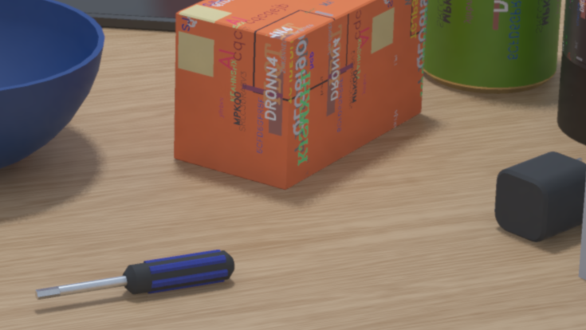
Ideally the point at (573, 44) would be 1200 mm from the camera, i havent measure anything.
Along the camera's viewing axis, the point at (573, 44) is 1309 mm out.
